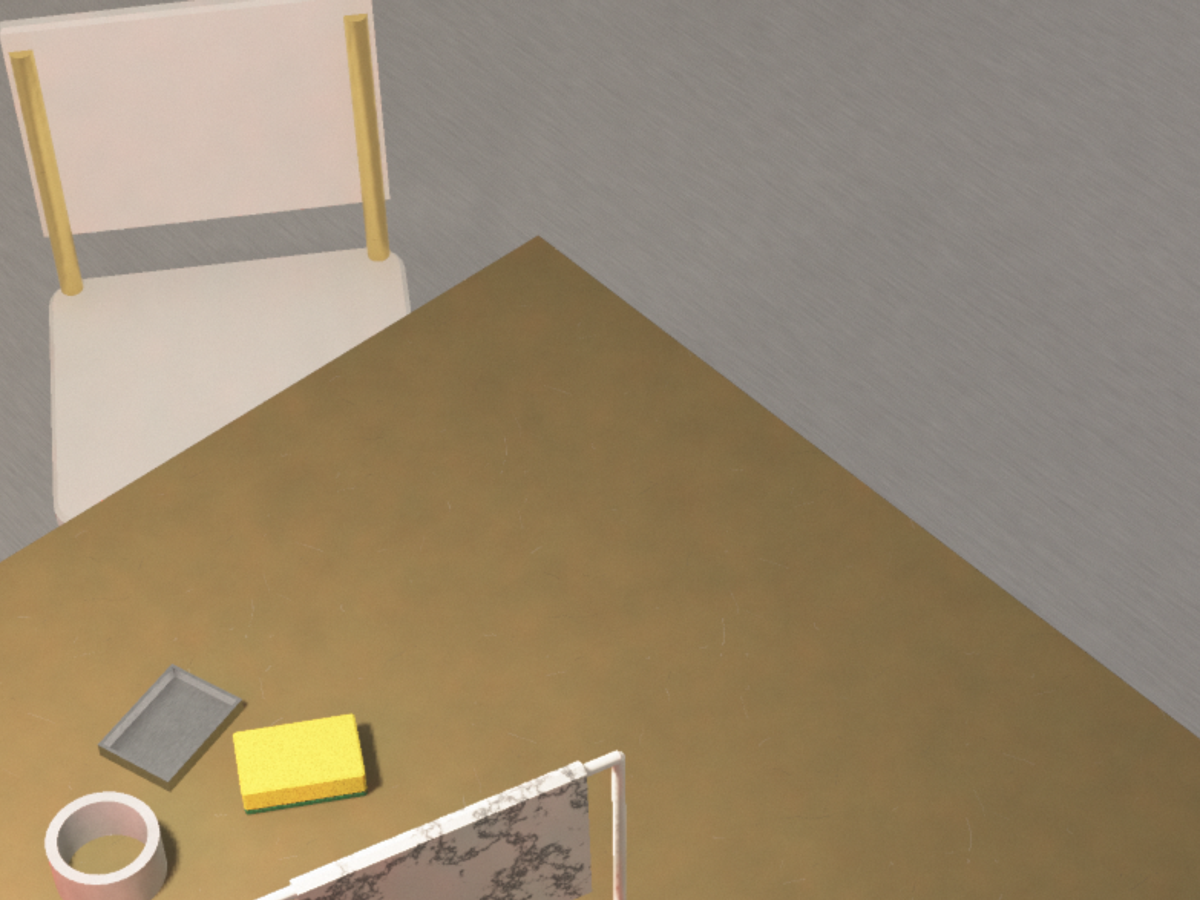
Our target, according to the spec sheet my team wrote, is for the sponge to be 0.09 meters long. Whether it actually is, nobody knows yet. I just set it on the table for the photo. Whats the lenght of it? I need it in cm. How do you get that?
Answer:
Distance: about 236.9 cm
Edge pixels: (240, 774), (361, 754)
Size in the image = sqrt((361 - 240)^2 + (774 - 754)^2) = 123 px
Focal length: about 2790 px
Actual size = distance * size in the image / focal length = 236.9 * 123 / 2790 = 10.4 cm
